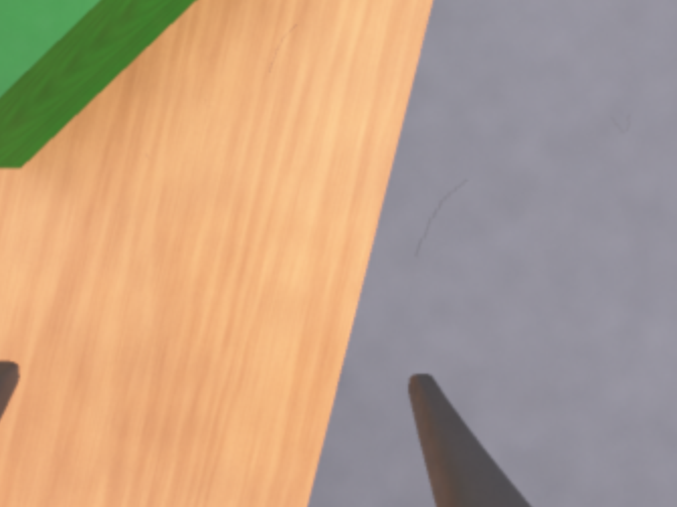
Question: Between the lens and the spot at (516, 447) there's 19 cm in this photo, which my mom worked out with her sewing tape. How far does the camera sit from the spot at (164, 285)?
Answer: Around 18.6 cm.

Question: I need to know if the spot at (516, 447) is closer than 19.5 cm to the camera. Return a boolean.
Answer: True

